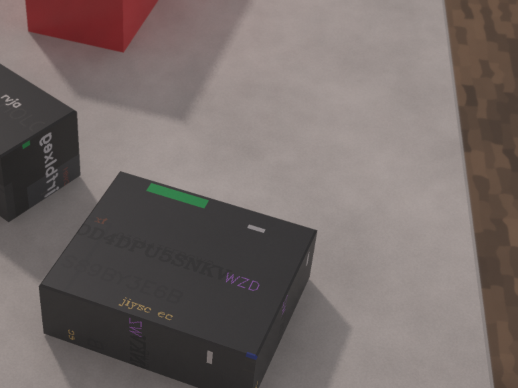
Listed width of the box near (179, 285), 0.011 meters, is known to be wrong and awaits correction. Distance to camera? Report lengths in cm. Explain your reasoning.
Actual size ~ 8.8 cm
Endpoints: (69, 242), (289, 320)
Size in pixels = sqrt((289 - 69)**2 + (320 - 242)**2) = 233 px
Focal length ~ 1040 px
Distance from the camera = focal length * actual size / size in pixels = 1040 * 8.8 / 233 = 39.3 cm
